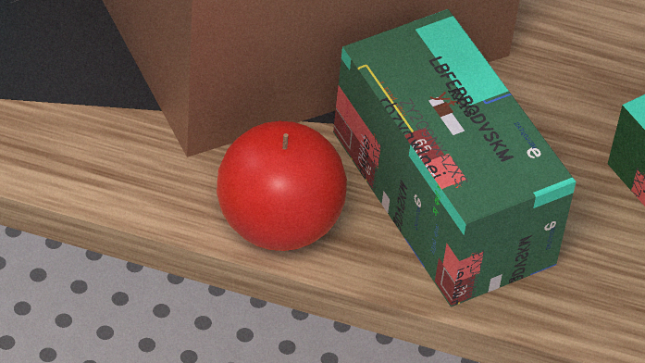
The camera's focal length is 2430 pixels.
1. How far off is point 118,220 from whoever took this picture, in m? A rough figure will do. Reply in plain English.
The depth of point 118,220 is 1.3 m.
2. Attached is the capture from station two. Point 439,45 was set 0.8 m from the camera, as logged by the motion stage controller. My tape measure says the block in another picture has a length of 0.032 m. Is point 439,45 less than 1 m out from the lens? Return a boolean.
true
